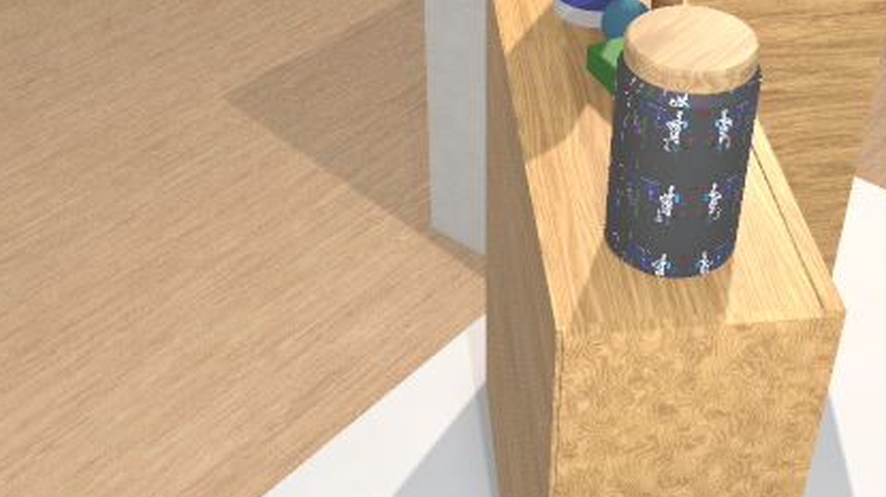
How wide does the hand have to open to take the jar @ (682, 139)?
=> 3.1 inches
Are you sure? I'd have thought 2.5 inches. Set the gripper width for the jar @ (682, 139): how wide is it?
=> 3.1 inches
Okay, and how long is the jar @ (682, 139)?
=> 6.3 inches
